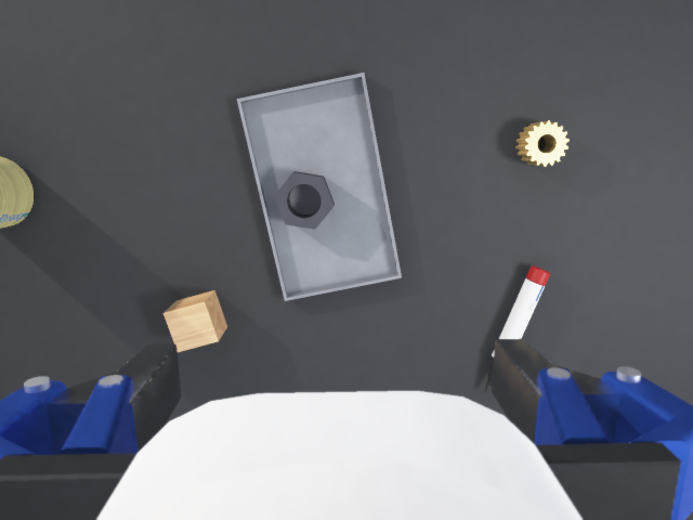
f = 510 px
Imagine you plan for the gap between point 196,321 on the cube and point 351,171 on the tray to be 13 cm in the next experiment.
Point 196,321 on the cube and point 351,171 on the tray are 16.1 cm apart.
